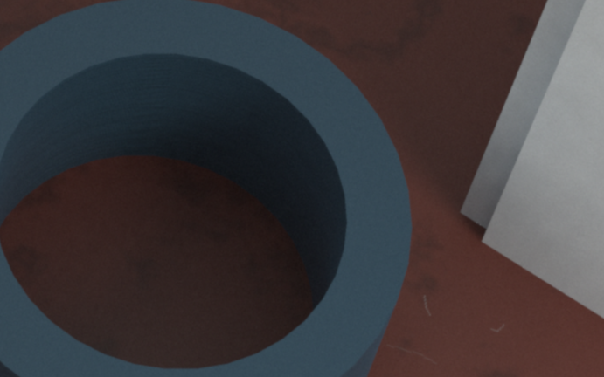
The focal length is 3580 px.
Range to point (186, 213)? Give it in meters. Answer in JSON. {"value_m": 0.82}
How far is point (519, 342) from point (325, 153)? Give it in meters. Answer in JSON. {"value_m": 0.072}
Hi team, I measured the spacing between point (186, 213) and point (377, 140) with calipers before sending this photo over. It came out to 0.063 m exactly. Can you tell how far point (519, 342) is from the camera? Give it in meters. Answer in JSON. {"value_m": 0.855}
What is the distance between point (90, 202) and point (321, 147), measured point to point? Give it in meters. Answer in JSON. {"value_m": 0.068}
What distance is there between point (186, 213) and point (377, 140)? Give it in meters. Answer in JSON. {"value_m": 0.063}
